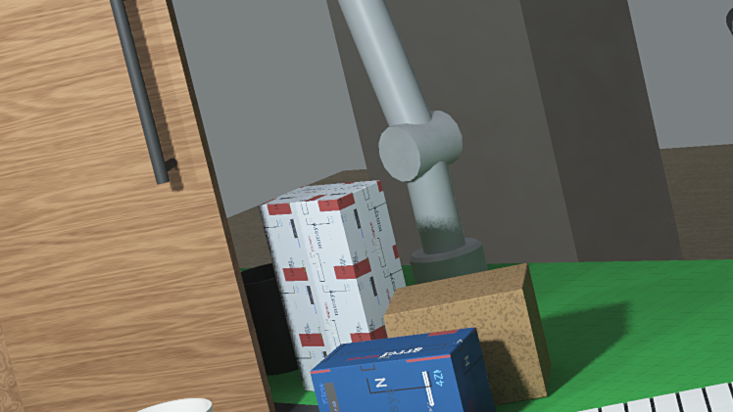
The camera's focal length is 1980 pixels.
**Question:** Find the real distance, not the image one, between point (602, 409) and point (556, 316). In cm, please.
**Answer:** 36 cm

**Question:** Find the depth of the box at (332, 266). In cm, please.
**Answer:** 170 cm

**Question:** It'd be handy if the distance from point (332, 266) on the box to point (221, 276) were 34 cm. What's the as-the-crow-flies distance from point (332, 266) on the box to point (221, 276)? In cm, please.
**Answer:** 11 cm

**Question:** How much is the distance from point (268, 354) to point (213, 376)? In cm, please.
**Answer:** 18 cm

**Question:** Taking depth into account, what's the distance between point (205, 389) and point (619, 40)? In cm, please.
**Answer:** 296 cm

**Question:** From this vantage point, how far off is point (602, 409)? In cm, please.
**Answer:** 146 cm

